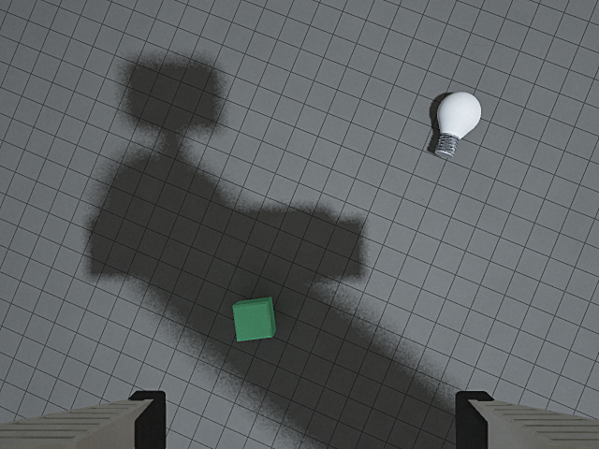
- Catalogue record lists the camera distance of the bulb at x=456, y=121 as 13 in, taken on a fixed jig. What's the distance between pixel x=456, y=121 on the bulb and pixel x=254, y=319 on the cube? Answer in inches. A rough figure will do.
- Straight line: 8 in.
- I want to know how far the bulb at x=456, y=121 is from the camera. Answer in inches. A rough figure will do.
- It's 13 in, as stated.
